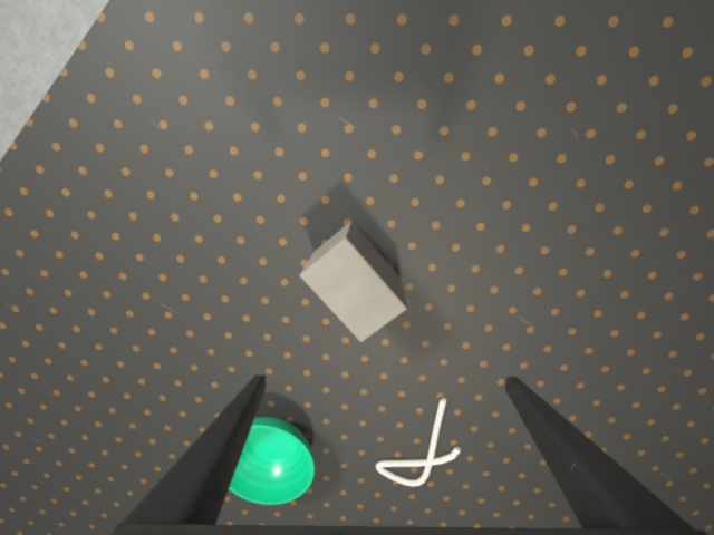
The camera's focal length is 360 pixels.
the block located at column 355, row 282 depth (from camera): 24 cm
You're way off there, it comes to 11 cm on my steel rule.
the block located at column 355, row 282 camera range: 11 cm
